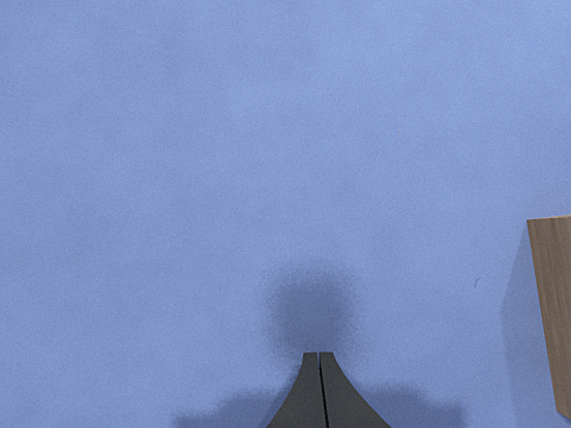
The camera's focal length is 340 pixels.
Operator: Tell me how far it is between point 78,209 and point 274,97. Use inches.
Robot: 4 inches.
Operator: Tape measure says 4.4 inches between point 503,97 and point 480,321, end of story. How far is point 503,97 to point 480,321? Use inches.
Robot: 4.4 inches.
